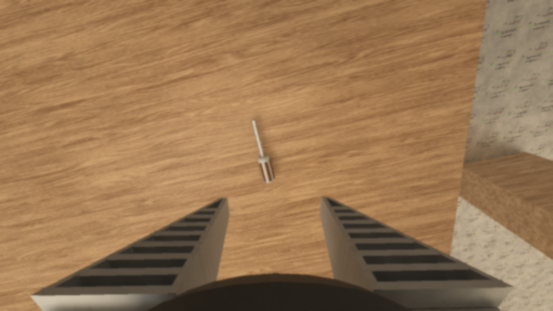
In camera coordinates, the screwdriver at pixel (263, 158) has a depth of 405 mm.
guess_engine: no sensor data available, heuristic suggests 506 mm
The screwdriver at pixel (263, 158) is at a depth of 405 mm.
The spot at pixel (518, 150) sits 1262 mm from the camera.
